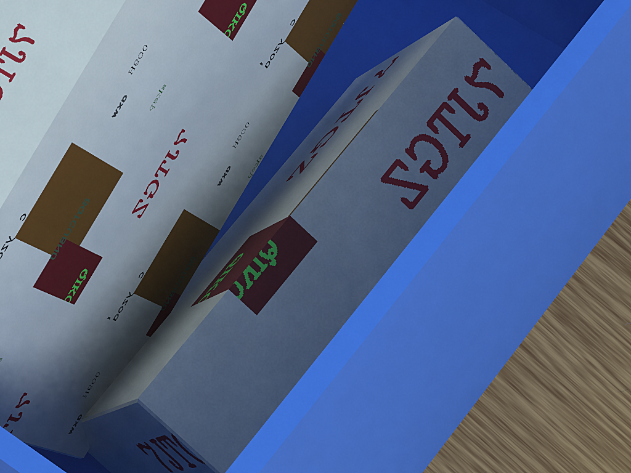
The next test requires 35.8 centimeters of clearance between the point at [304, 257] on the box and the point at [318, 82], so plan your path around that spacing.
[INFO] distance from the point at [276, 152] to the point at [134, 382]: 15 centimeters
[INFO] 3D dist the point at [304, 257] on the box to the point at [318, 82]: 14.9 centimeters
